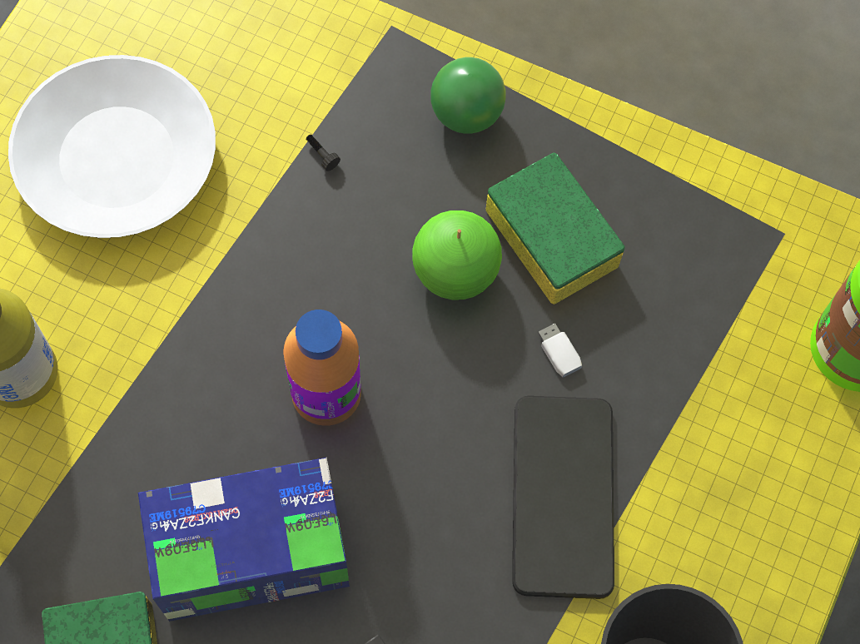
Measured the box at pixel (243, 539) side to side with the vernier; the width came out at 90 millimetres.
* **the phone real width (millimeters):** 50
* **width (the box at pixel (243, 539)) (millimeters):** 90
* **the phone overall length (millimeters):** 104
